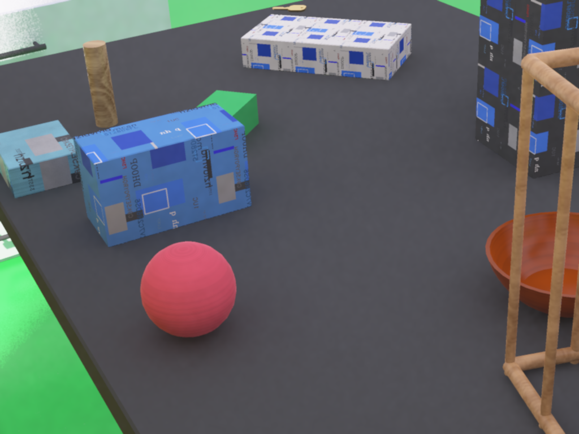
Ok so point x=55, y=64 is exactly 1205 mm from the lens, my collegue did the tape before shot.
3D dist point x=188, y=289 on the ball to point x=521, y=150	237 mm
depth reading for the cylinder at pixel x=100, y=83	999 mm
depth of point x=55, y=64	1205 mm
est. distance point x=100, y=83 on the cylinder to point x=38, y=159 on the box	142 mm
